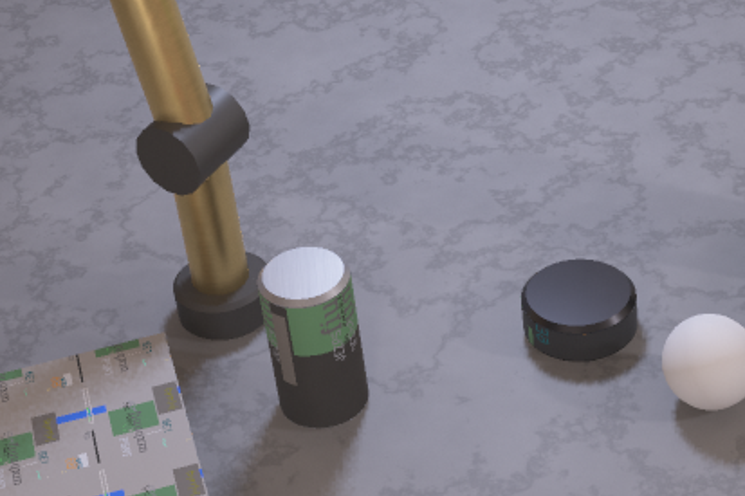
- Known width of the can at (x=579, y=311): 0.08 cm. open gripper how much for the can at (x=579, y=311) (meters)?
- I think there's been a mix-up: it looks like 0.08 metres, not 0.08 cm.
